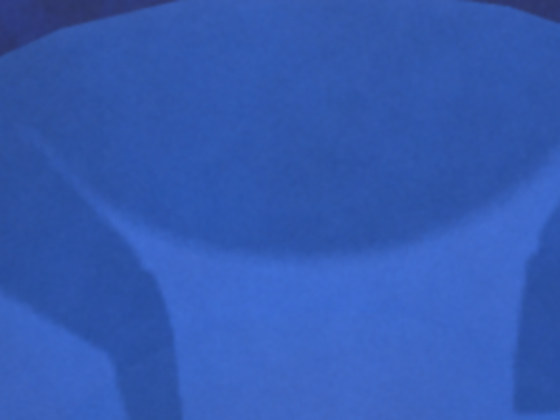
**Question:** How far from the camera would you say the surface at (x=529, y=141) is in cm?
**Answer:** 9.2 cm

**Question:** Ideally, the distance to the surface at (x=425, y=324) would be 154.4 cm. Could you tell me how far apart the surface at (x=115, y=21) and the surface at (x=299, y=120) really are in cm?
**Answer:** 3.1 cm

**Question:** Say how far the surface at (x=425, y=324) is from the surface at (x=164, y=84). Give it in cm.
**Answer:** 6.4 cm

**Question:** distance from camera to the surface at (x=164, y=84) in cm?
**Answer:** 9.4 cm

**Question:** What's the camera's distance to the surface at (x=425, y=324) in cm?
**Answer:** 10.9 cm

